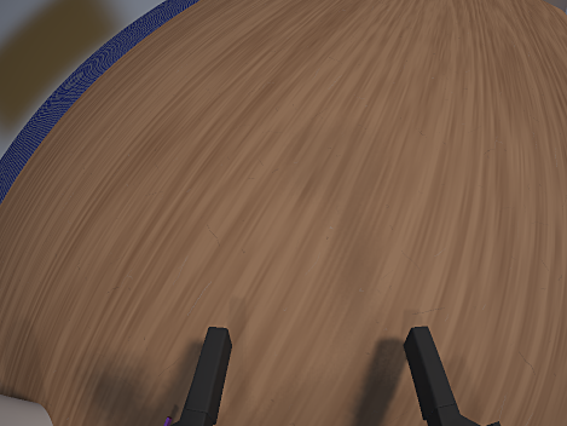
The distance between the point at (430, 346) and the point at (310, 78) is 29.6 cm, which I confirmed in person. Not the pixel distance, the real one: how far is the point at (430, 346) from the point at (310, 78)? 29.6 cm
